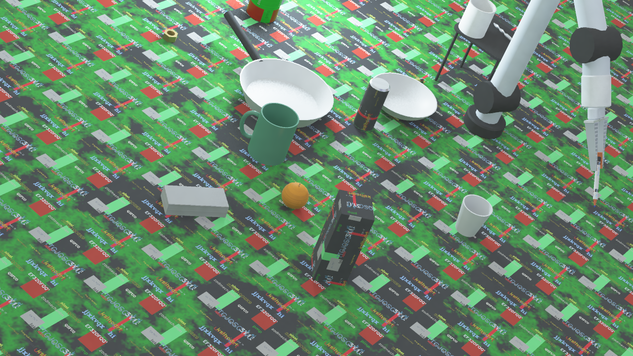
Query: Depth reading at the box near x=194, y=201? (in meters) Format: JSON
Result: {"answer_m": 2.77}
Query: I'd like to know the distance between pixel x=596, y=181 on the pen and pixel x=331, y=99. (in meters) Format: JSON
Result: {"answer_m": 0.67}
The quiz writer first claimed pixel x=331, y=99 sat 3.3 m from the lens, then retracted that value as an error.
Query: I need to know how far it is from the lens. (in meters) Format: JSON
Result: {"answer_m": 3.2}
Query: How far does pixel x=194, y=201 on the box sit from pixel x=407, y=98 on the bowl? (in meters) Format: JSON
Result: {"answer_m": 0.82}
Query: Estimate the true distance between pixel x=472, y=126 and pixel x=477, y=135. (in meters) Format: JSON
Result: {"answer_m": 0.03}
